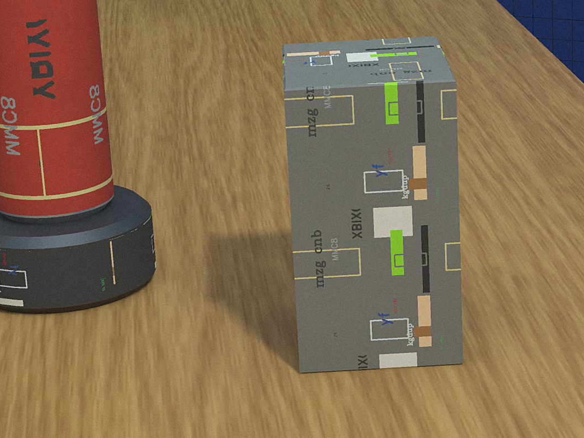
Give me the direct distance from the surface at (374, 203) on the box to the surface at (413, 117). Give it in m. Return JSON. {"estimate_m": 0.036}
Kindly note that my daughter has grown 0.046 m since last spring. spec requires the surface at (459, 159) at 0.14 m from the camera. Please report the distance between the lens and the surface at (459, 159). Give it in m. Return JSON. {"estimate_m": 0.931}
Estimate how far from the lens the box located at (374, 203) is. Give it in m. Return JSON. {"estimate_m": 0.65}
